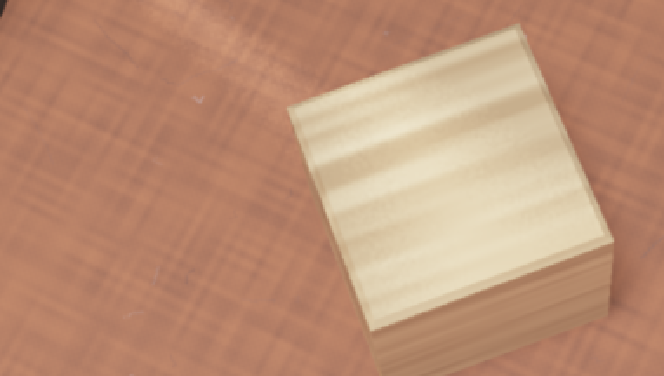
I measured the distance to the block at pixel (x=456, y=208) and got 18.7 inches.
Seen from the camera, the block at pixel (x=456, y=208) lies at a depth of 18.7 inches.
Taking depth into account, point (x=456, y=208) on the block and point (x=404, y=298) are 0.9 inches apart.
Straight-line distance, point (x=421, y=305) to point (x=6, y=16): 6.2 inches.
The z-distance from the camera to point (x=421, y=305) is 18.4 inches.
